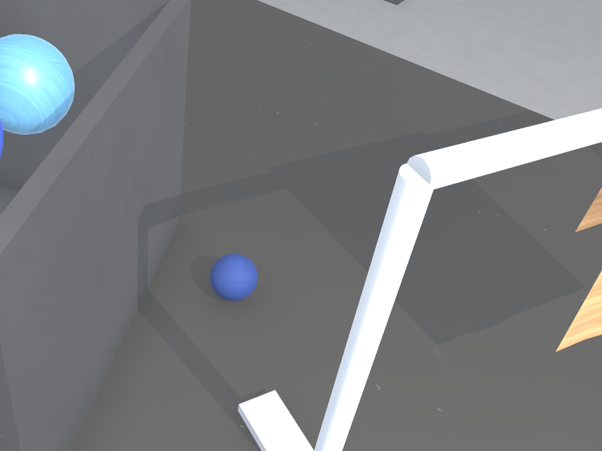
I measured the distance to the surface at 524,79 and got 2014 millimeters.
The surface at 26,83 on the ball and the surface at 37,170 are 96 millimeters apart.
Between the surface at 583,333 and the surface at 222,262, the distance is 204 millimeters.
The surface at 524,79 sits 2014 millimeters from the camera.
